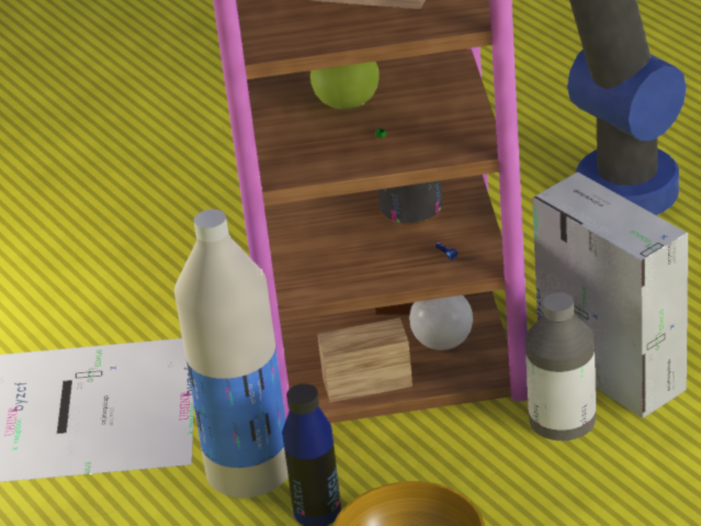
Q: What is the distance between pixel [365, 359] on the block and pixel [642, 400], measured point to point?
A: About 0.9 feet.
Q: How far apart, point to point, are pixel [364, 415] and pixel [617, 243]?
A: Roughly 1.1 feet in a straight line.
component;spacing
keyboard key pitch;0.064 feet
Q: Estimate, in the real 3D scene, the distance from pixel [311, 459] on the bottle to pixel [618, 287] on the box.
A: Roughly 1.2 feet in a straight line.
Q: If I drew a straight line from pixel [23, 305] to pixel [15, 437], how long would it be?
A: About 0.8 feet apart.
